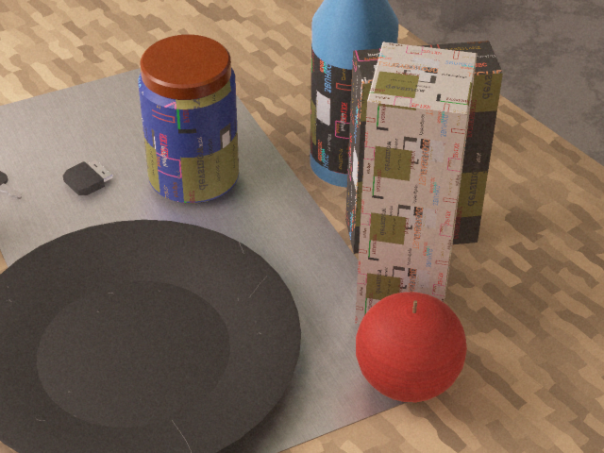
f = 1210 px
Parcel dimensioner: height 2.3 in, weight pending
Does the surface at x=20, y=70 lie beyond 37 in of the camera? yes
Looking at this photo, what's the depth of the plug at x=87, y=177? approximately 40 in
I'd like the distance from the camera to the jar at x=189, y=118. approximately 36.9 in
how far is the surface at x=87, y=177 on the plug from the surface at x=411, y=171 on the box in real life approximately 13.2 in
